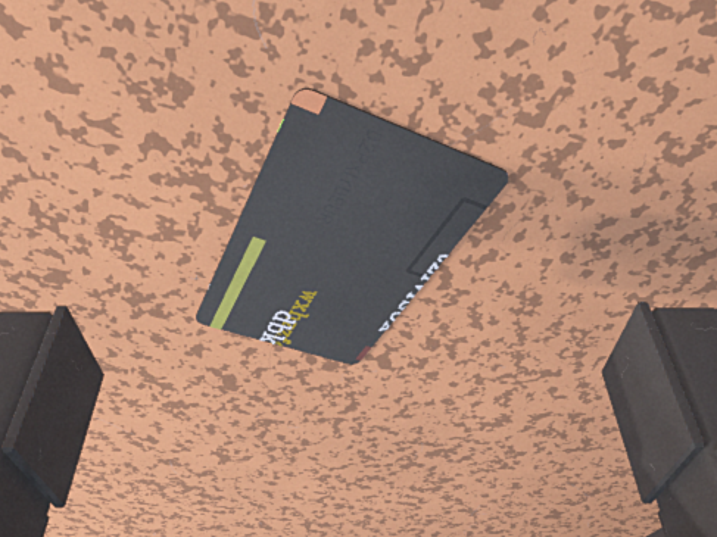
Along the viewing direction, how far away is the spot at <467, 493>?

It's about 0.278 m away.

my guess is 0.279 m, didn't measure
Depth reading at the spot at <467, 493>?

It's about 0.278 m away.

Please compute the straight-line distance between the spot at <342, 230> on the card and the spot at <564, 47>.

Straight line: 0.066 m.

